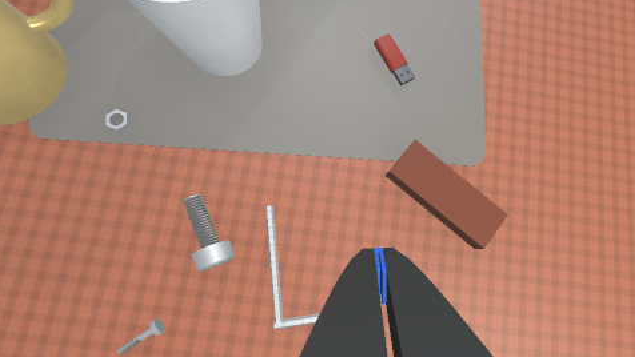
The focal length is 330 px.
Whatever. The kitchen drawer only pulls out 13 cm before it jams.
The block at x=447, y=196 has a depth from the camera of 21 cm.
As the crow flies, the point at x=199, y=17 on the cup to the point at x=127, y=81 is 11 cm.
